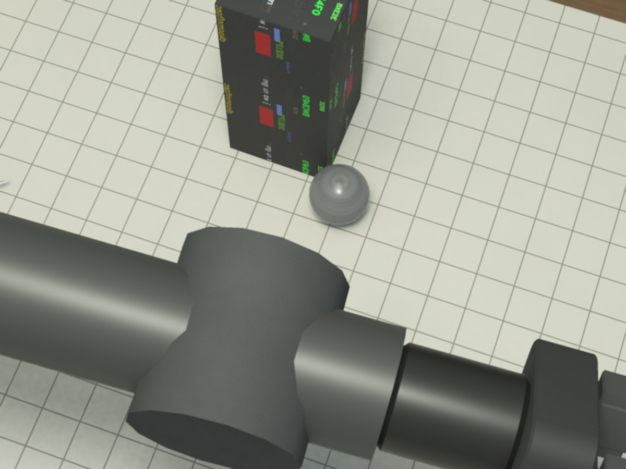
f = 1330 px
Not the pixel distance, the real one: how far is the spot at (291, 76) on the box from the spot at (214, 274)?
Approximately 22.8 centimetres
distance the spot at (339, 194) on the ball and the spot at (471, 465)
Approximately 29.6 centimetres
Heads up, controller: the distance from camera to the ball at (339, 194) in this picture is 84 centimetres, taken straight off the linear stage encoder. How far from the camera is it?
84 centimetres
